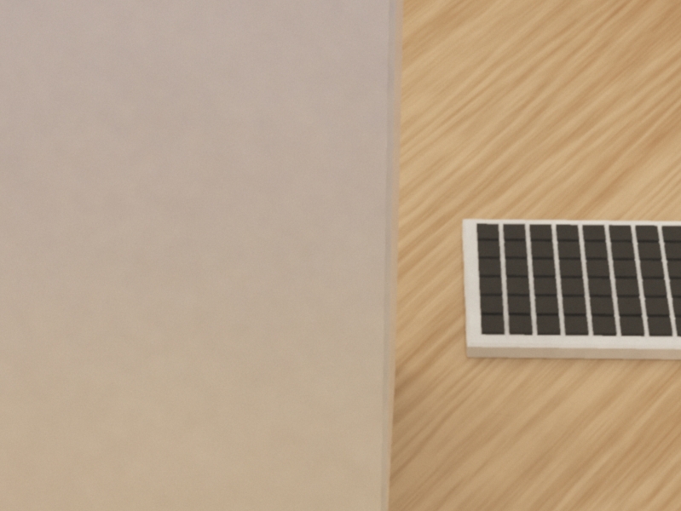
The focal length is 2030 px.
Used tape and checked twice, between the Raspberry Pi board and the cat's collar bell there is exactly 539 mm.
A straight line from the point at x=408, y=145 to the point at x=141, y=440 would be 444 mm long.
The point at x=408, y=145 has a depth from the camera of 1552 mm.
